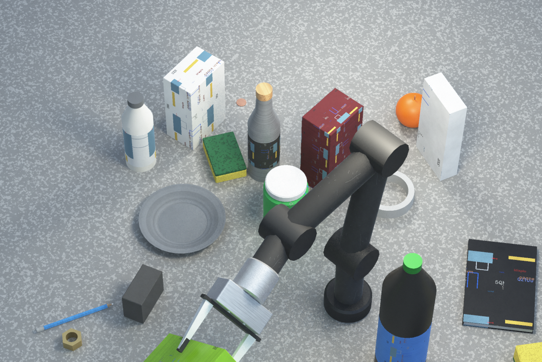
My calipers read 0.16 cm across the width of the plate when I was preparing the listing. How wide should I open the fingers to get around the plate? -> I think there's been a mix-up: it looks like 0.16 m, not 0.16 cm.
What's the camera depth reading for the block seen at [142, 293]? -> Approximately 2.78 m.
